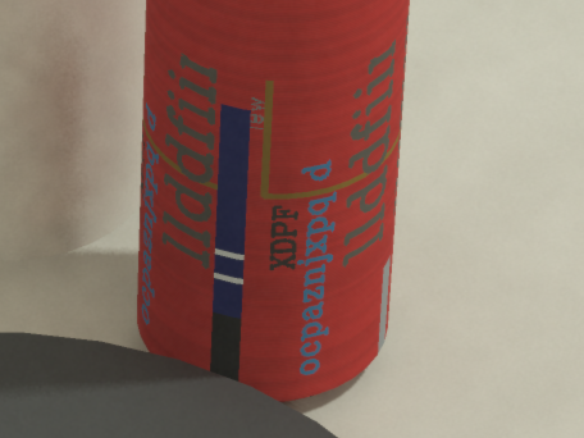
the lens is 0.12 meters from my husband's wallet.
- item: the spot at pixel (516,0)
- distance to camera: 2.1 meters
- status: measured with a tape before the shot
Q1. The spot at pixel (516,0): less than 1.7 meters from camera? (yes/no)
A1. No.

